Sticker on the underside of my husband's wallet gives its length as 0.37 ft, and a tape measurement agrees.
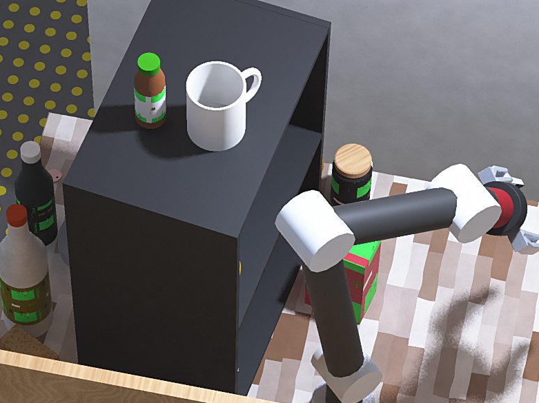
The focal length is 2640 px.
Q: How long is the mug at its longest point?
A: 0.4 ft
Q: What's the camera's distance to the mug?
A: 12 ft
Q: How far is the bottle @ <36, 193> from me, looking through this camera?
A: 13.2 ft
